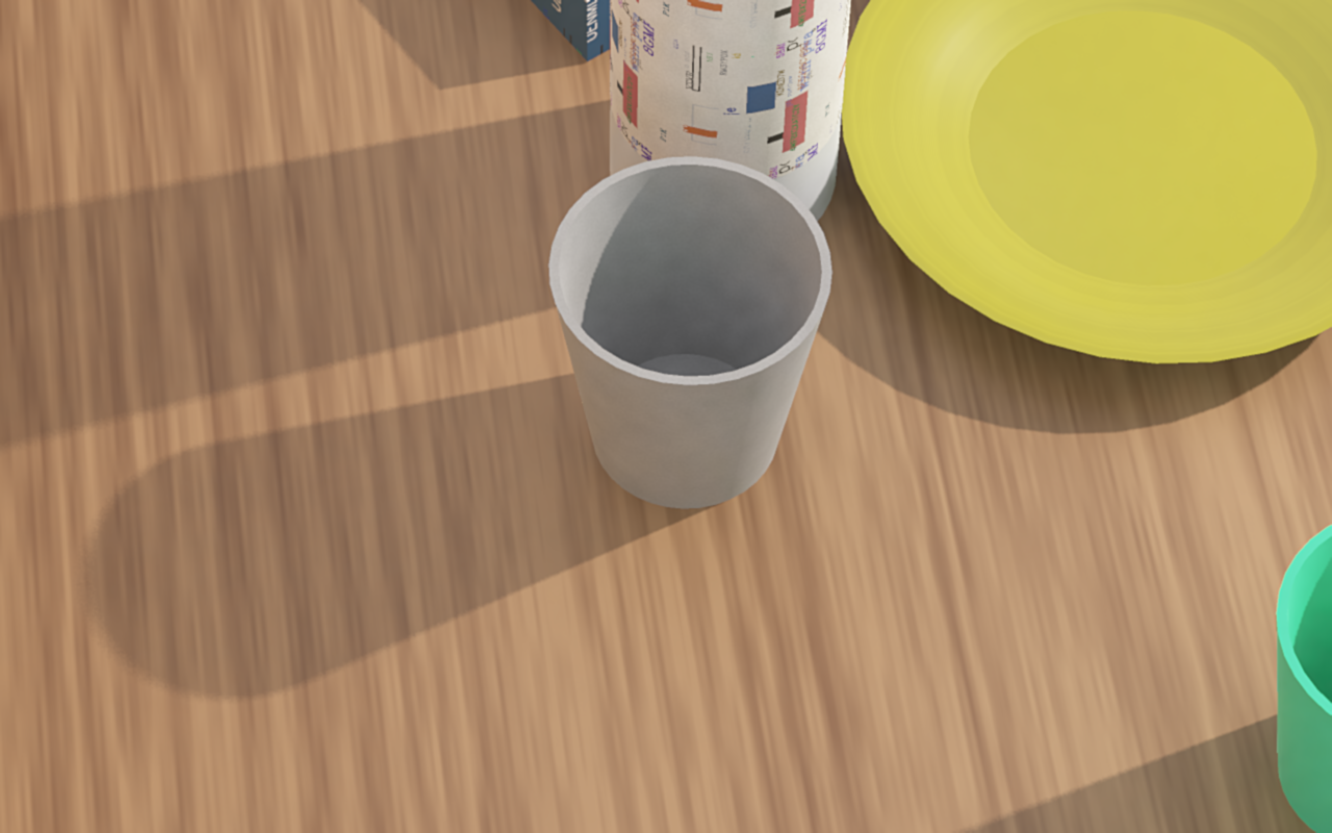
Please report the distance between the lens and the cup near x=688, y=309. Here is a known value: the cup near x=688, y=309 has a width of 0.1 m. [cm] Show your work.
Actual size = 10.0 cm (your figure)
Opposite edges: (551, 284), (803, 370)
Size in the image = sqrt((803 - 551)^2 + (370 - 284)^2) = 266 px
Focal length ≈ 4030 px
Depth = focal length * actual size / size in the image = 4030 * 10.0 / 266 = 151.5 cm
